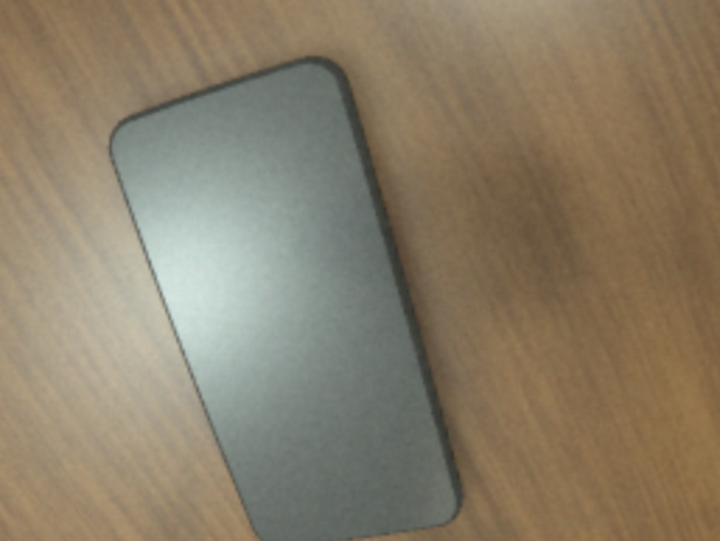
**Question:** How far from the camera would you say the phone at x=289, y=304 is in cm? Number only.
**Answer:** 24

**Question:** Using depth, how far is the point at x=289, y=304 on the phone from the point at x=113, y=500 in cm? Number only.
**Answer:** 10.8

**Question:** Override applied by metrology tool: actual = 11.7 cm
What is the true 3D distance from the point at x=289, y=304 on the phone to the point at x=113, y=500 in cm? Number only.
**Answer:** 11.7

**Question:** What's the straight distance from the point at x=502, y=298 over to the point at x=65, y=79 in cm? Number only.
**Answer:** 15.8

